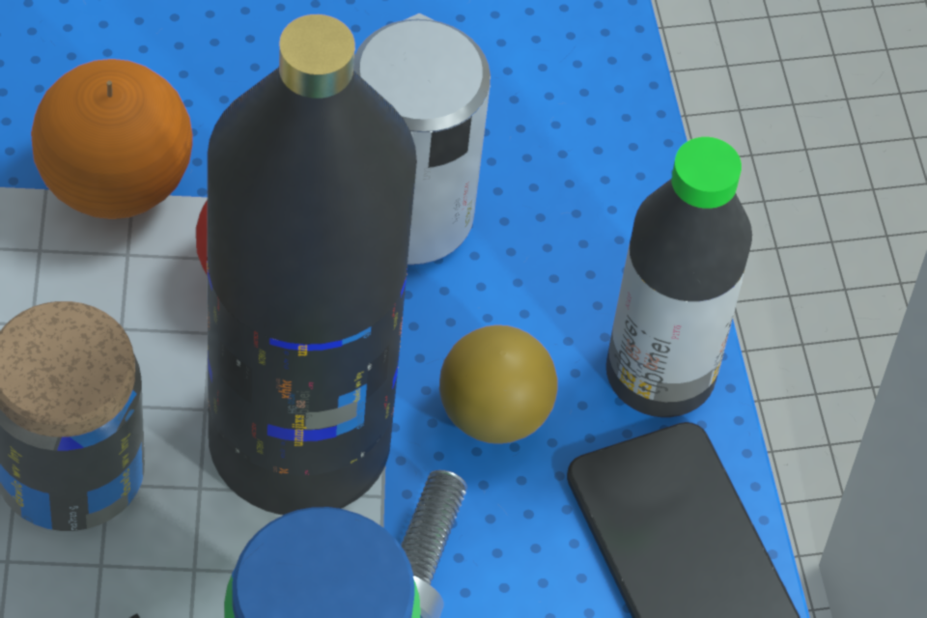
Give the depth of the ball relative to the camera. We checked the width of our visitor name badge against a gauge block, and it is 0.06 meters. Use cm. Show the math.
Real span ~ 5.6 cm
Edge pixels: (449, 351), (547, 417)
Apparent span = sqrt((547 - 449)**2 + (417 - 351)**2) = 118 px
Focal length ~ 3160 px
Distance = focal length * real span / apparent span = 3160 * 5.6 / 118 = 150.0 cm
